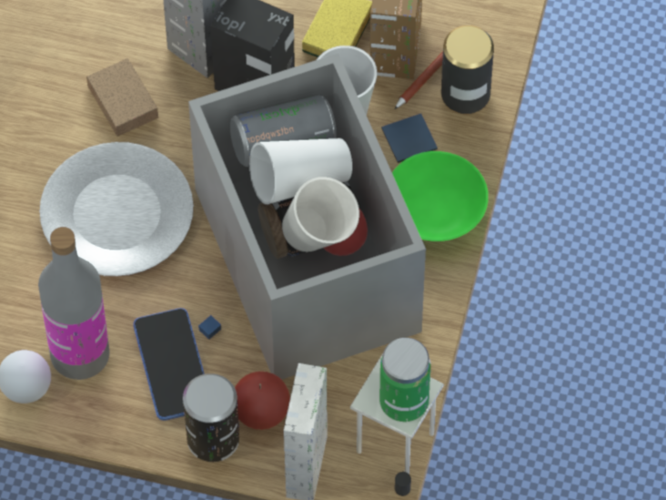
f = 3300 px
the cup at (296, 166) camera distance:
4.07 m.
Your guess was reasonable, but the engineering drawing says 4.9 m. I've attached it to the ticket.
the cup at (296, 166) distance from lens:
4.9 m.
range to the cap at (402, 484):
4.9 m.
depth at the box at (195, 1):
5.11 m.
